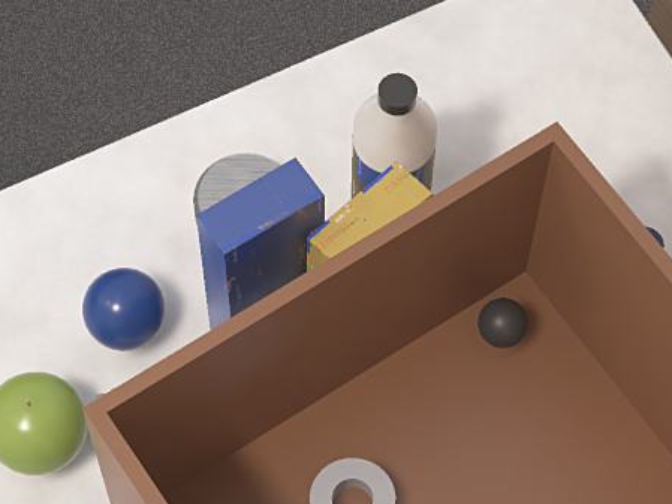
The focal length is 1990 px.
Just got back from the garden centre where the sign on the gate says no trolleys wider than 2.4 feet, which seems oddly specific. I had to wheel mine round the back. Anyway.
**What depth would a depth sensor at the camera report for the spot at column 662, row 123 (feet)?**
Roughly 5.6 feet.

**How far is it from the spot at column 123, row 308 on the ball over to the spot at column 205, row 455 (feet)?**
I get 0.4 feet.

